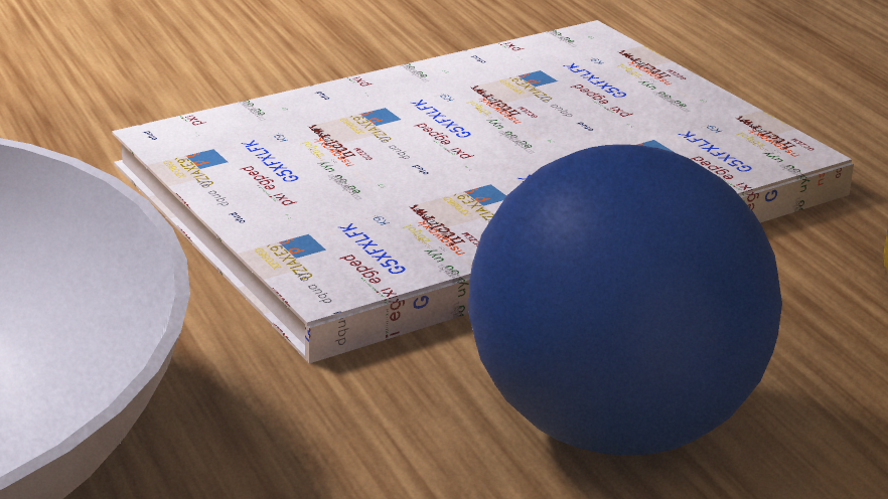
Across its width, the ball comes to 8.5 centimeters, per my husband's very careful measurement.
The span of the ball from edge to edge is 8.5 centimeters.
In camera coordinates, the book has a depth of 62.9 centimeters.
